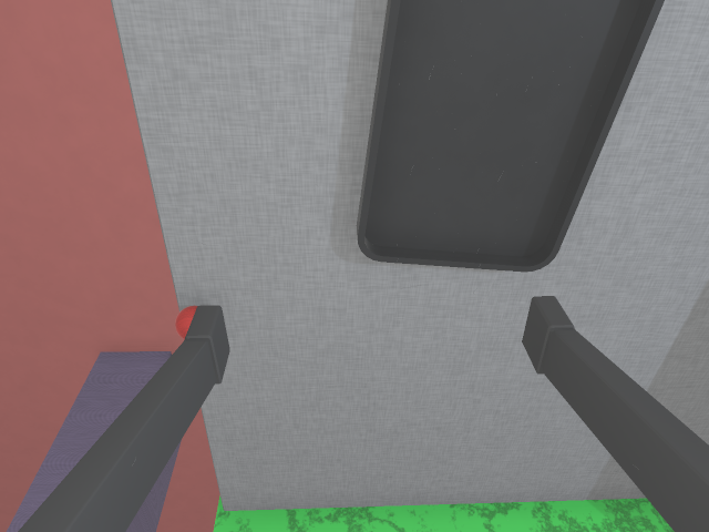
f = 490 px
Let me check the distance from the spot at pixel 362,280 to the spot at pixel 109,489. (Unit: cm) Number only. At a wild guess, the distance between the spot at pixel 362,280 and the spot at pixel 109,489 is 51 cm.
44.6

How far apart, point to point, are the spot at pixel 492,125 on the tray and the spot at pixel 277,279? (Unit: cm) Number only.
27

